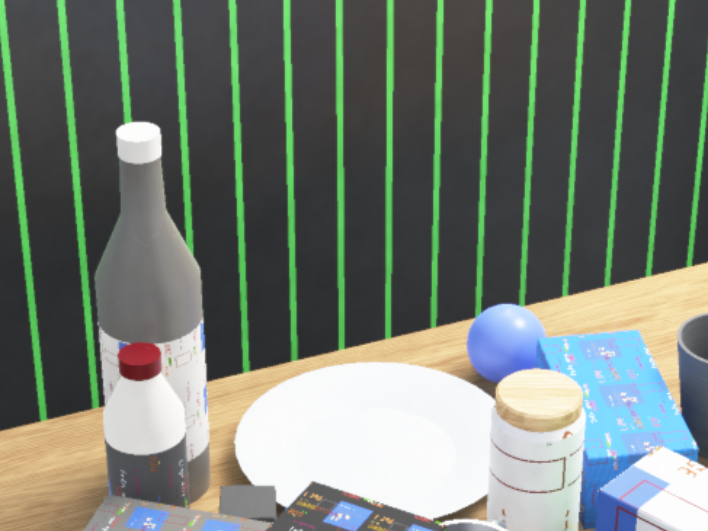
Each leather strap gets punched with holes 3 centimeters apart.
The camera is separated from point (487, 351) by 165 centimeters.
